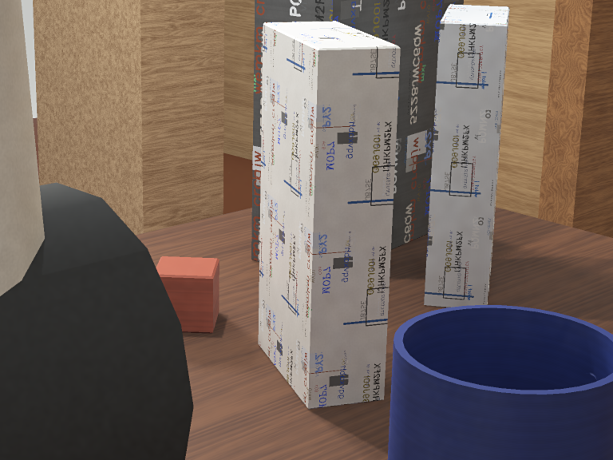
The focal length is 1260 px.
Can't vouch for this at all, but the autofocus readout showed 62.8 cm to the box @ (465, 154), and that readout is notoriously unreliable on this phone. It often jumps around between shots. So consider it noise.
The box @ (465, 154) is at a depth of 71.6 cm.
